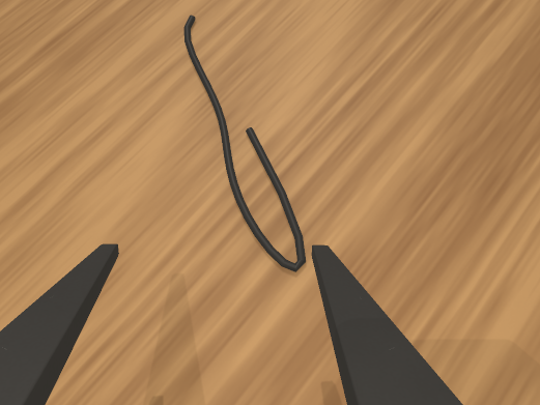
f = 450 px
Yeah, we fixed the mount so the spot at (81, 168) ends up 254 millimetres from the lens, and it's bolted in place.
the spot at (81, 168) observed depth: 254 millimetres
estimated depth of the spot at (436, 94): 260 millimetres
